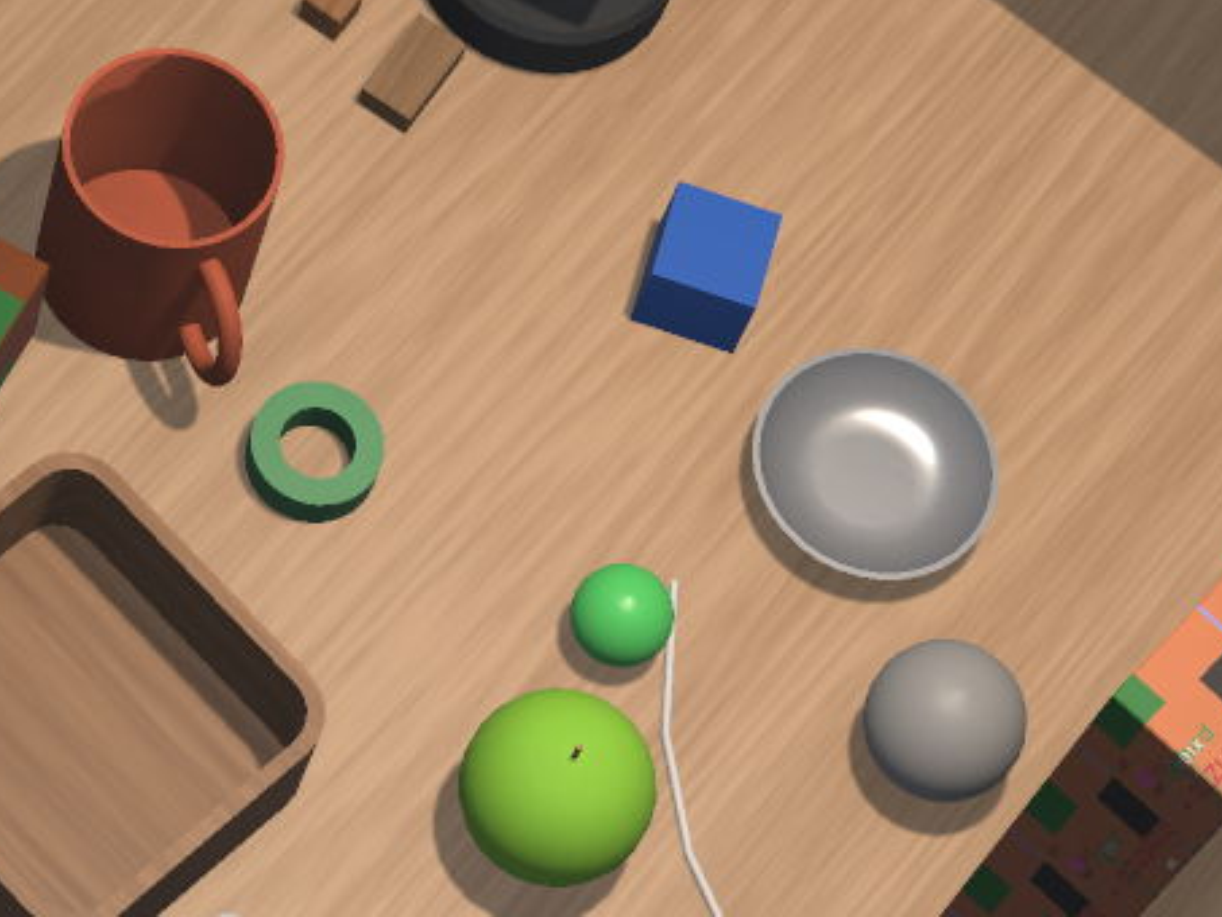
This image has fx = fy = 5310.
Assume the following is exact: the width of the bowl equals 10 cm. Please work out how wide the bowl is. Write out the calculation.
True span: about 10.0 cm, as given
So the width is 10.0 cm.
